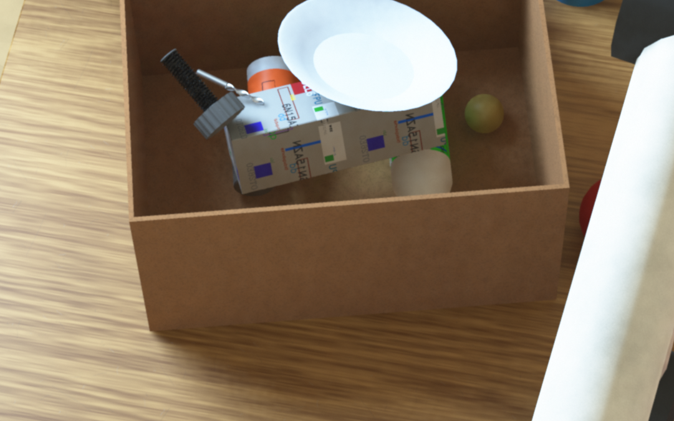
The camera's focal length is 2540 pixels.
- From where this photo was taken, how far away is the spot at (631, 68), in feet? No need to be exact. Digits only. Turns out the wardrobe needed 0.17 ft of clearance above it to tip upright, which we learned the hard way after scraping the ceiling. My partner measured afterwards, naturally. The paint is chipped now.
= 9
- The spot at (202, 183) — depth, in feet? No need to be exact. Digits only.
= 8
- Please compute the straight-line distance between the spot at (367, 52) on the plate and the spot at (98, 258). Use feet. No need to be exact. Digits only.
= 1
